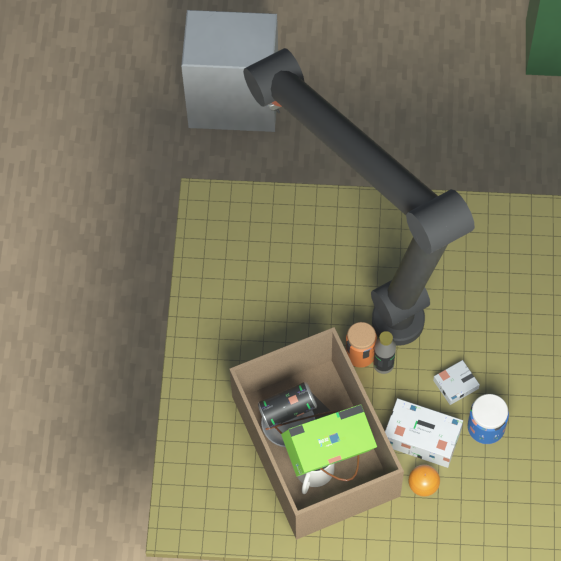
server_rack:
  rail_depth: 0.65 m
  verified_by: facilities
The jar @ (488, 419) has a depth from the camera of 4.22 m.
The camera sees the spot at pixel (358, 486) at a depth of 4.09 m.
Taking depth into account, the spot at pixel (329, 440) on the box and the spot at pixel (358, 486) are 0.12 m apart.
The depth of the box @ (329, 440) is 4.12 m.
